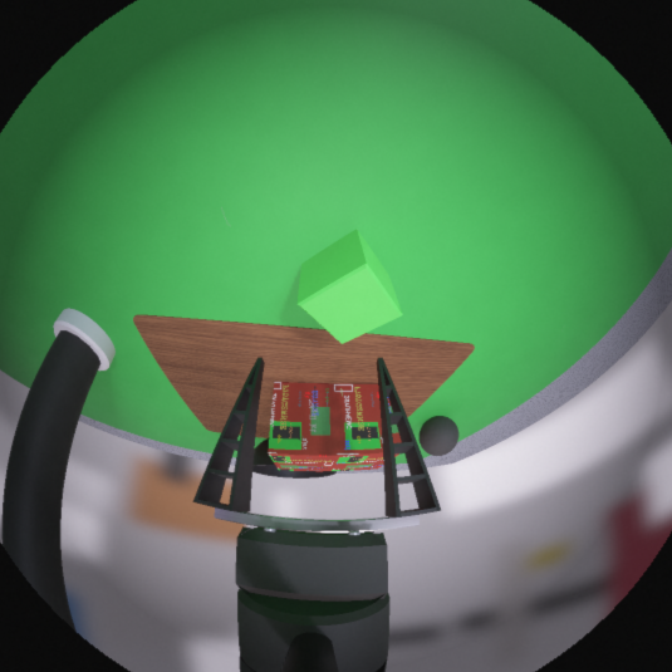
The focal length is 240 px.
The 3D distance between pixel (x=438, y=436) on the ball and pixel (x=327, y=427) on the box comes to 0.196 metres.
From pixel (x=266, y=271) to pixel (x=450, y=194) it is 0.121 metres.
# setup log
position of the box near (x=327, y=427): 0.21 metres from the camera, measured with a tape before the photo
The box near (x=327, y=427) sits 0.21 metres from the camera.
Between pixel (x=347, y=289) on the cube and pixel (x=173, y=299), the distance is 0.131 metres.
